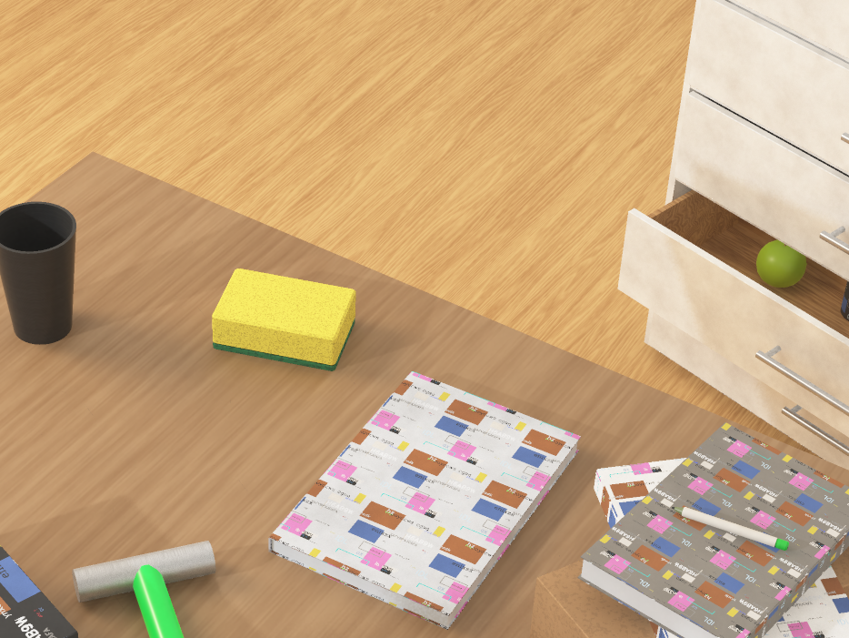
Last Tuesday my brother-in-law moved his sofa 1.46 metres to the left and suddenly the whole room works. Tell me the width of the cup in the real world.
0.07 metres
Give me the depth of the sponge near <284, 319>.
1.82 metres
